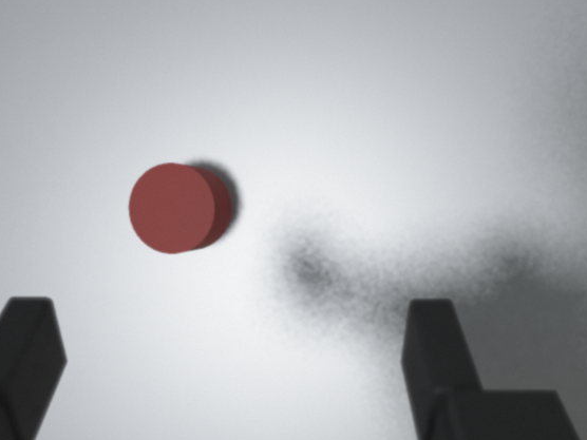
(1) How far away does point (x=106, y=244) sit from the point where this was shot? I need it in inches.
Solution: around 10 in
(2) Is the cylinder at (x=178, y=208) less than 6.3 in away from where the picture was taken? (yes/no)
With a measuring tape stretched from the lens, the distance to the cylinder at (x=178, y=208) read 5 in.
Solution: yes
